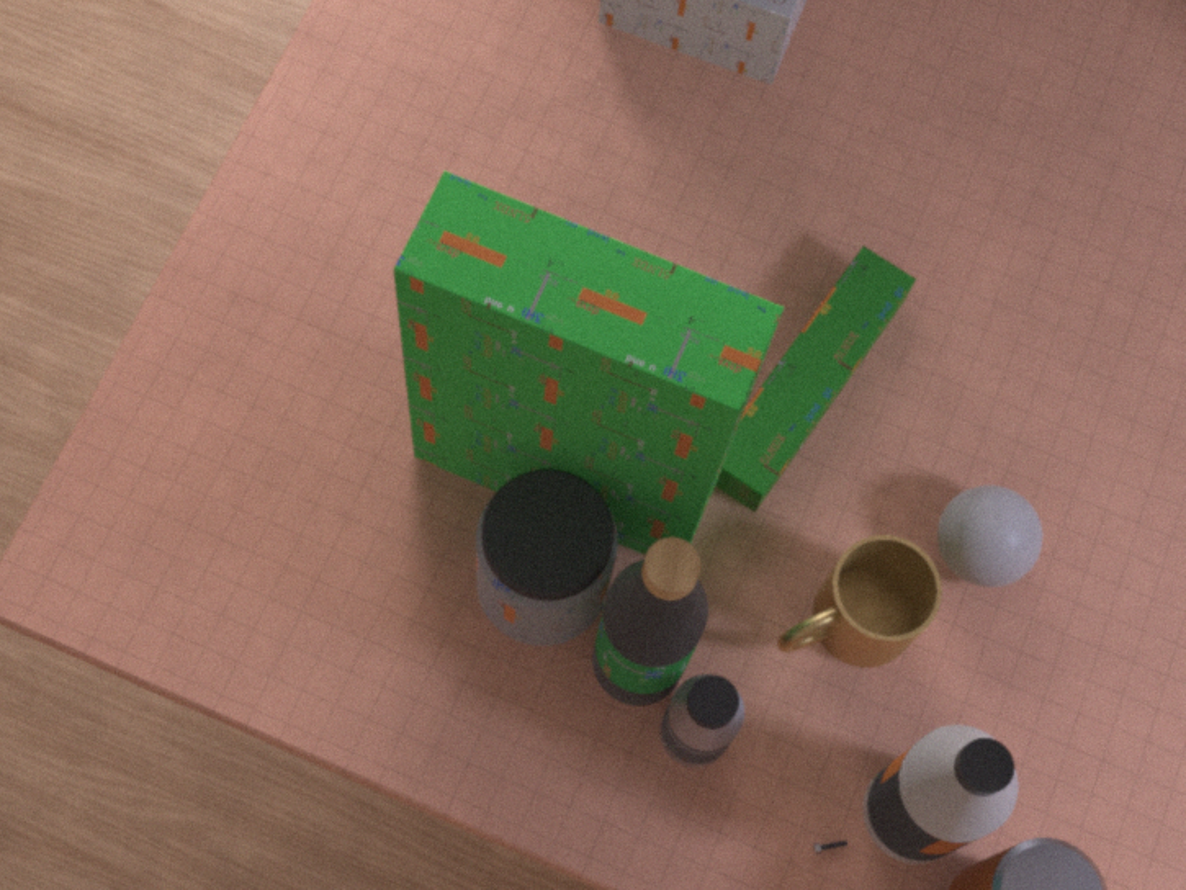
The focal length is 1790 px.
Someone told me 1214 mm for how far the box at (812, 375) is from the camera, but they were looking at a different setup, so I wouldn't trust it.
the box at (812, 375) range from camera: 1204 mm
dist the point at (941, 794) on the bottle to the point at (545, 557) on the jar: 263 mm
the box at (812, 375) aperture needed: 45 mm
